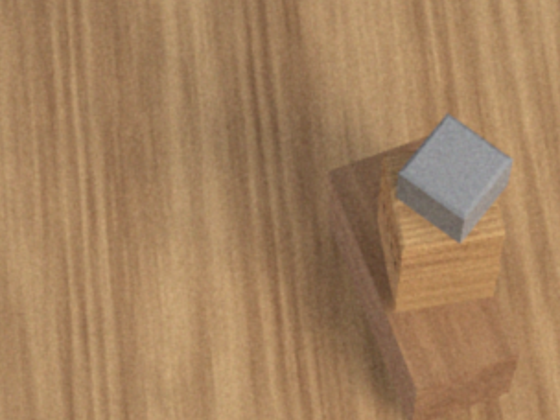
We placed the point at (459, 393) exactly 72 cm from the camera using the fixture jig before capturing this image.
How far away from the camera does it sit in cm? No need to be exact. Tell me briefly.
That's 72 cm.
